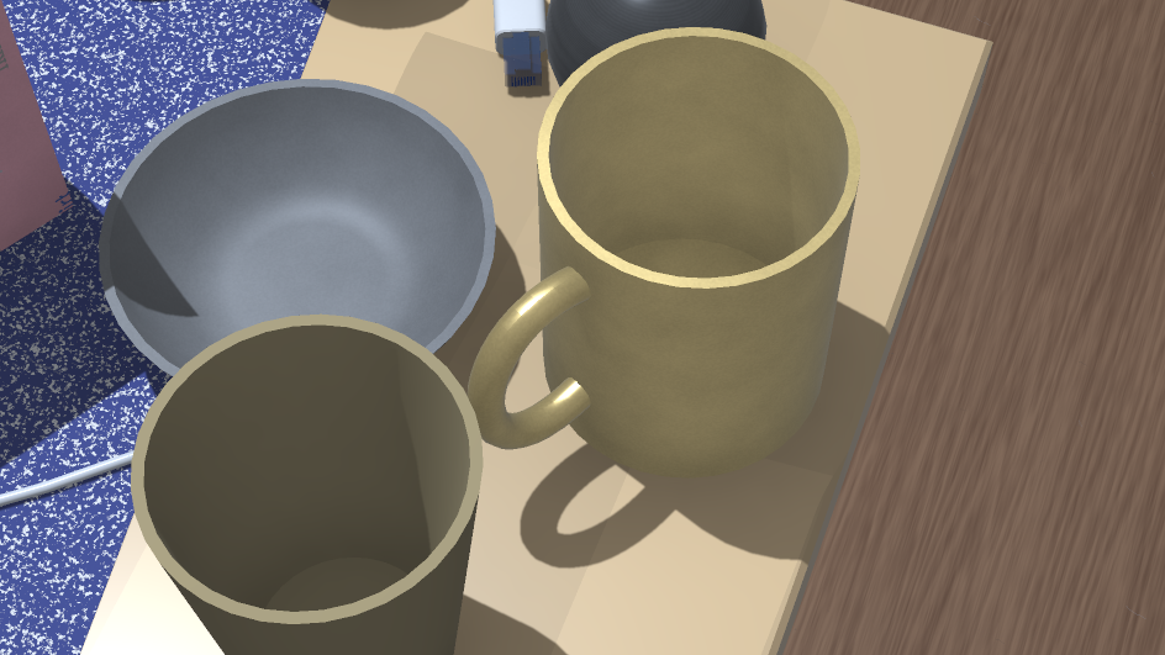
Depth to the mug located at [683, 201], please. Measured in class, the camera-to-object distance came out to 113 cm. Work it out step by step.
Depth = 113.0 cm (from the question)
Answer: 113.0 cm
